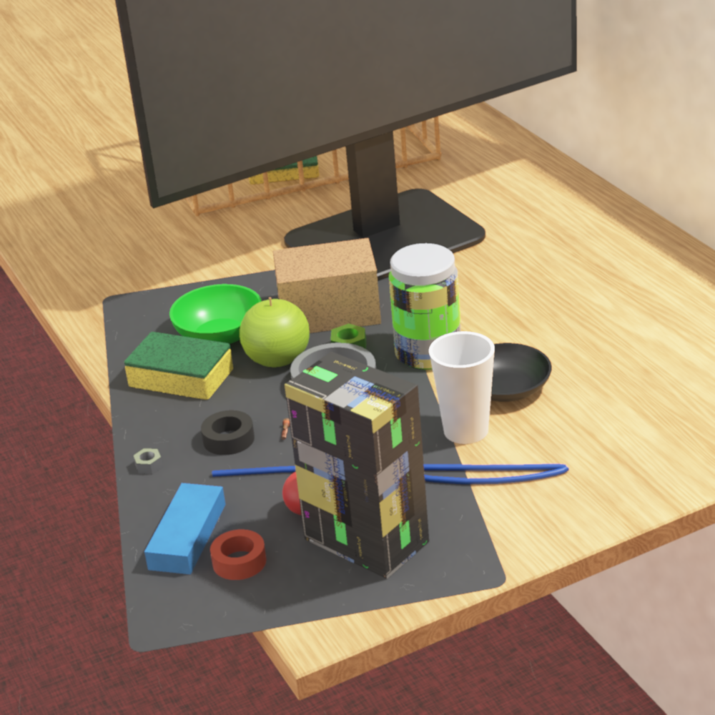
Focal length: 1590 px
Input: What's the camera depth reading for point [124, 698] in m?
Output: 2.57 meters
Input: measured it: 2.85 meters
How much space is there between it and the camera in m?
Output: 2.85 meters
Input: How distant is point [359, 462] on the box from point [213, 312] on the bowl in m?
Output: 0.58 meters
